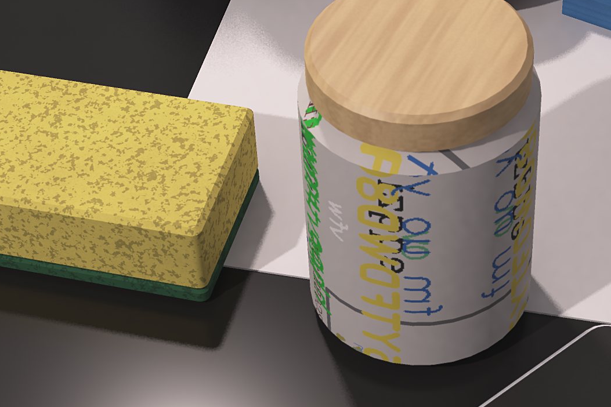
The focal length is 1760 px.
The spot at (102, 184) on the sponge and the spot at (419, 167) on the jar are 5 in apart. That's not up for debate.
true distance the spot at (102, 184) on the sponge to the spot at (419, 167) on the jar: 5 in
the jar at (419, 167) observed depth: 19 in
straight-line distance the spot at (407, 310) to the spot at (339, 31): 3 in
